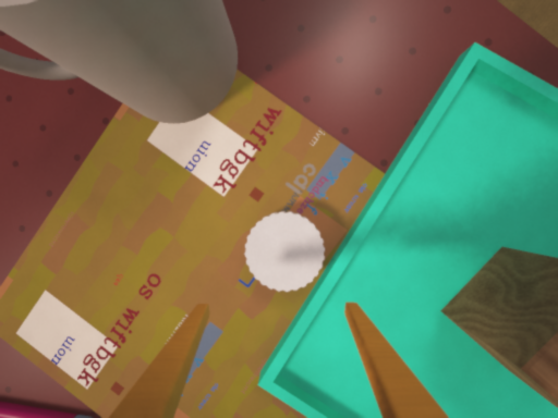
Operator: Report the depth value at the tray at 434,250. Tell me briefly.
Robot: Roughly 0.155 metres from the viewpoint.
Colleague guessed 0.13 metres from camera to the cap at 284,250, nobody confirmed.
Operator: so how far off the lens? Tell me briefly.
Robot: Approximately 0.143 metres.
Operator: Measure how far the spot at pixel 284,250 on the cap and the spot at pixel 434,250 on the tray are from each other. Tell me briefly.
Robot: roughly 0.099 metres
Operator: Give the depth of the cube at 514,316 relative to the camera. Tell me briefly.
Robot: Roughly 0.116 metres.
